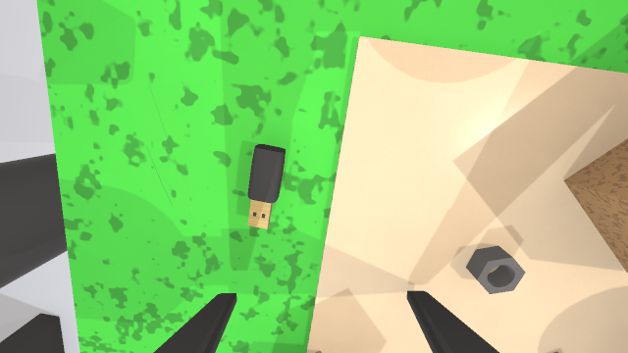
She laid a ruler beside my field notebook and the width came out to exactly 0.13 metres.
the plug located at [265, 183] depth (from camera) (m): 0.092
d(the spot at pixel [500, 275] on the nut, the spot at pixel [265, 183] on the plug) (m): 0.105
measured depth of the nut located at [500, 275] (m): 0.103
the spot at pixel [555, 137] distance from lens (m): 0.09
